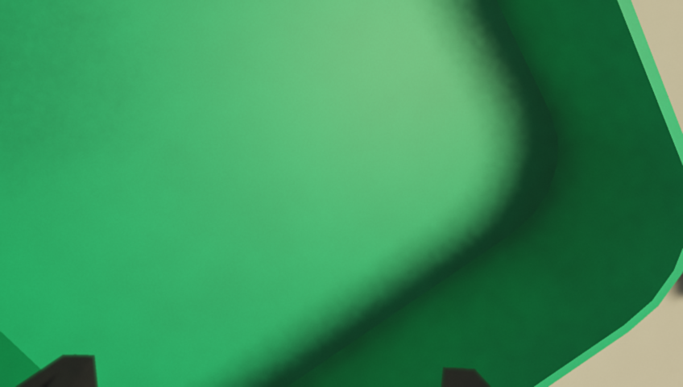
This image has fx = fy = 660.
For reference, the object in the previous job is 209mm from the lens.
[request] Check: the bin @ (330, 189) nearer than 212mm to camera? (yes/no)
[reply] no
